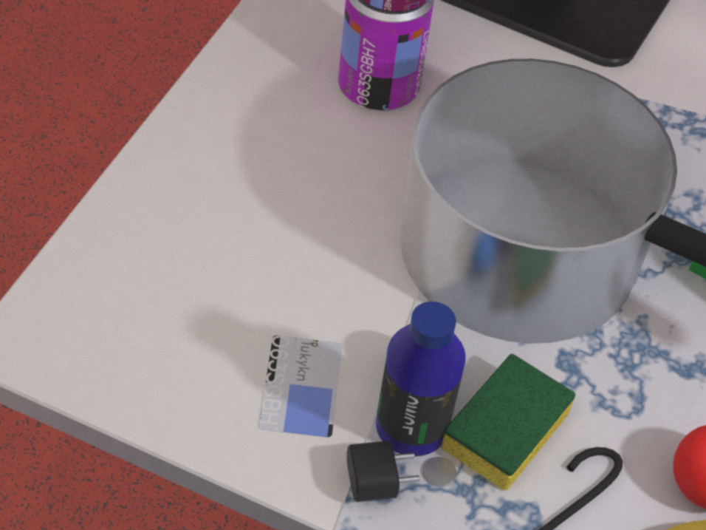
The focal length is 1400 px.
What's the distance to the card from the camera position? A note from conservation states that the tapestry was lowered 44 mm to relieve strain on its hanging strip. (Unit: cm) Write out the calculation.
Real size ≈ 5.3 cm
Endpoints: (266, 382), (336, 390)
Apparent size = √((336 - 266)² + (390 - 382)²) = 70 px
Distance from the camera = focal length · real size / apparent size = 1400 · 5.3 / 70 = 106.0 cm
